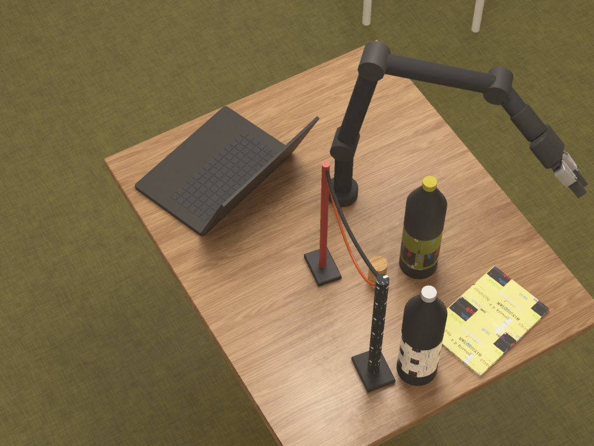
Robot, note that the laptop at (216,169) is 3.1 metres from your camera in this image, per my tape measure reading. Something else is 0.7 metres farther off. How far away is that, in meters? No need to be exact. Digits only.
3.8
